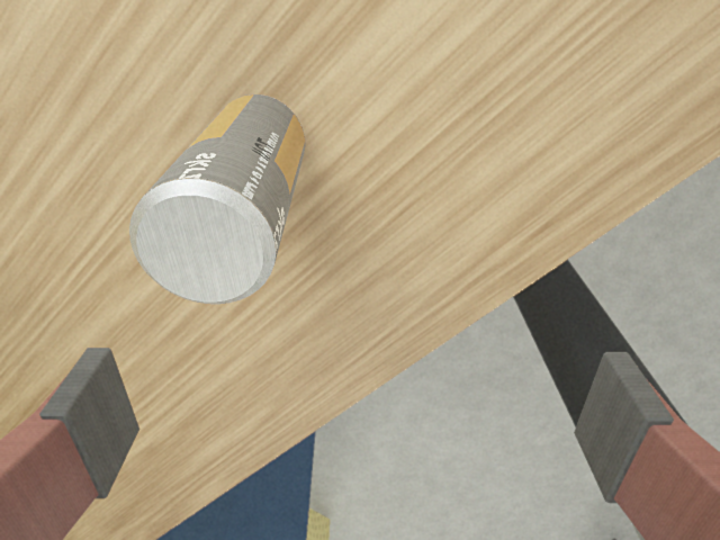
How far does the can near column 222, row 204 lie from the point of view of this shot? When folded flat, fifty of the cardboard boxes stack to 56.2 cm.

16.2 cm

